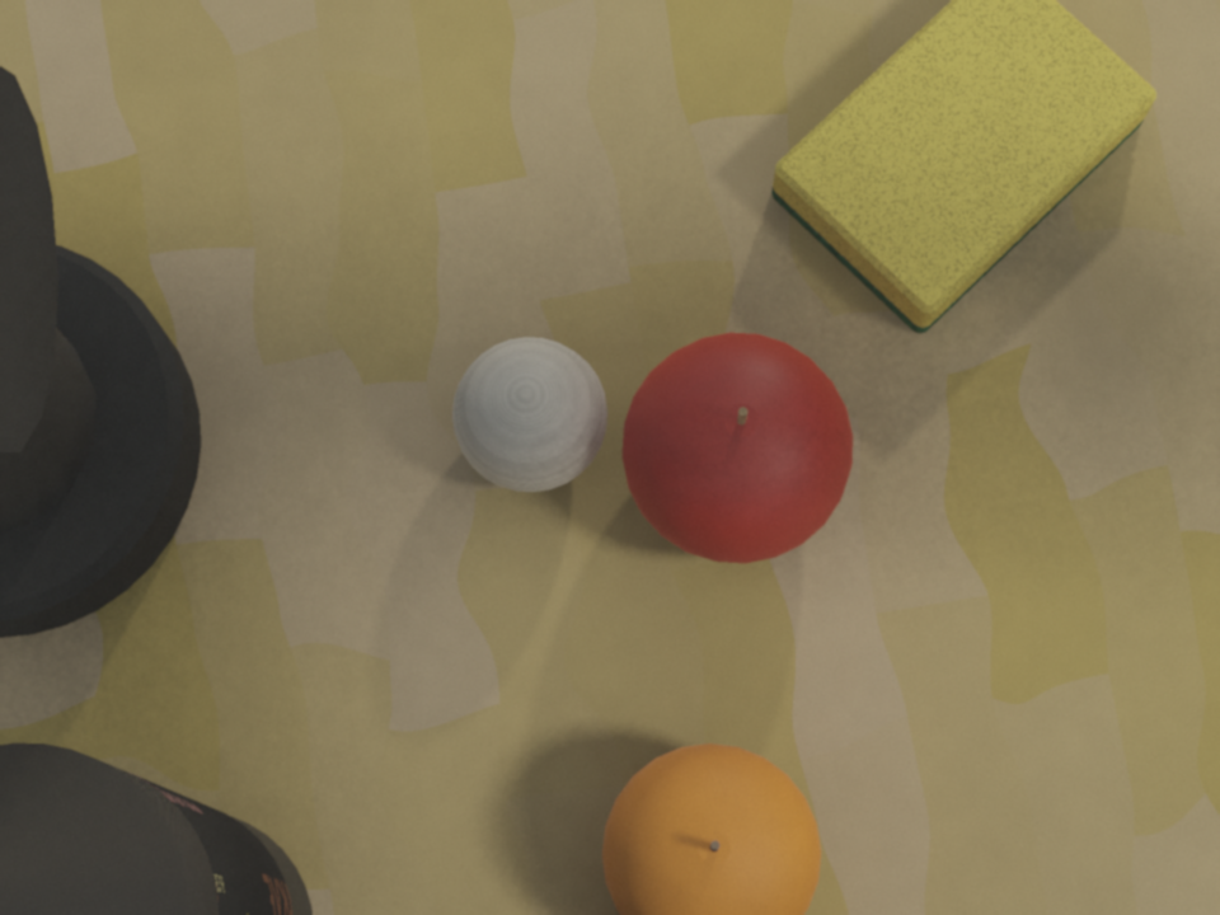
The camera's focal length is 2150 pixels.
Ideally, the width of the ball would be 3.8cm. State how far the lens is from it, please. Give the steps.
Physical span ≈ 4.7 cm
Opposite edges: (475, 360), (584, 469)
Span in pixels = √((584 - 475)² + (469 - 360)²) = 154 px
Distance from the camera = focal length × physical span / span in pixels = 2150 × 4.7 / 154 = 65.6 cm
